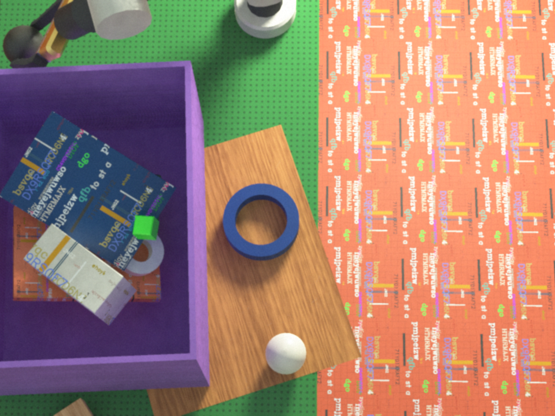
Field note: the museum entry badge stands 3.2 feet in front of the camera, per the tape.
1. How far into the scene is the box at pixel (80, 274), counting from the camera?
4.7 feet.
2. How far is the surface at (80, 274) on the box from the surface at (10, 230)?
0.9 feet.
